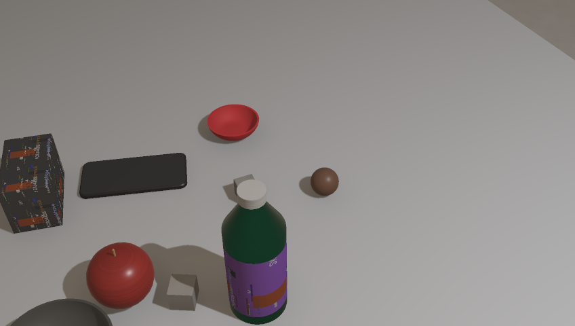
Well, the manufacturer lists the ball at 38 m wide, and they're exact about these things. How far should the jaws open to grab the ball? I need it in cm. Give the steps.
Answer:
38 m can't be right, so I'll go by the picture.
Depth ≈ 87.1 cm
Endpoints: (314, 171), (334, 191)
Size in the image = √((334 − 314)² + (191 − 171)²) = 28 px
Focal length ≈ 630 px
Actual size = depth × size in the image / focal length = 87.1 × 28 / 630 = 3.9 cm
